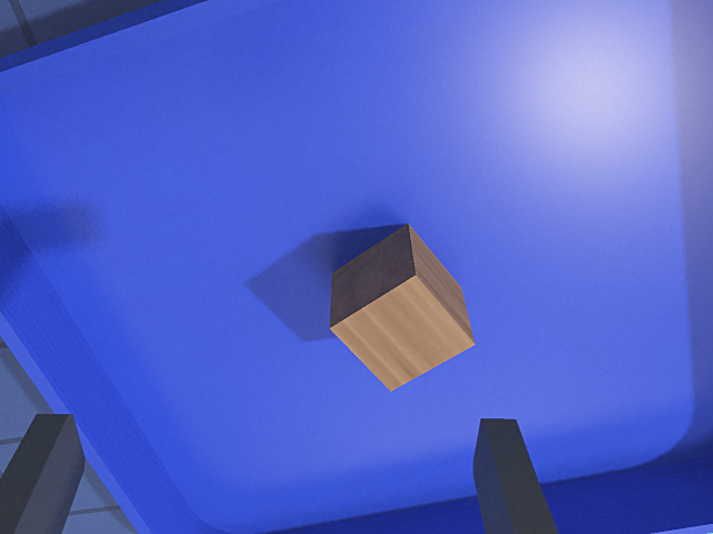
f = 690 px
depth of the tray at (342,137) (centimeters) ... 23.4
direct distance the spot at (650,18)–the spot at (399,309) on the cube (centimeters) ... 11.8
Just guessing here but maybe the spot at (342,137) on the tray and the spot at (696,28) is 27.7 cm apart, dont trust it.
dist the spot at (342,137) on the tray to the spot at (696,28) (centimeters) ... 11.3
